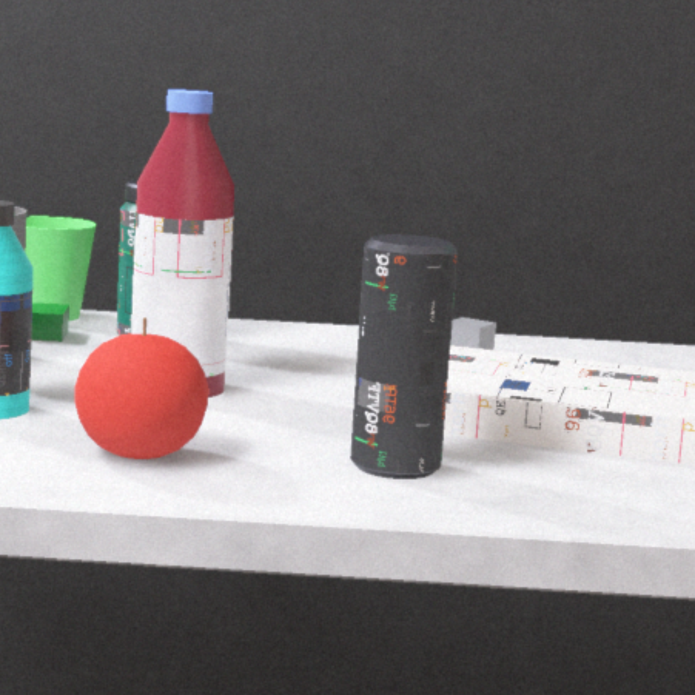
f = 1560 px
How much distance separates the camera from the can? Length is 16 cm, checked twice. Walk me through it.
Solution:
True size = 16.0 cm (your figure)
Endpoints: (393, 478), (412, 235)
Size in the image = sqrt((412 - 393)^2 + (478 - 235)^2) = 244 px
Depth = focal length * true size / size in the image = 1560 * 16.0 / 244 = 102.3 cm
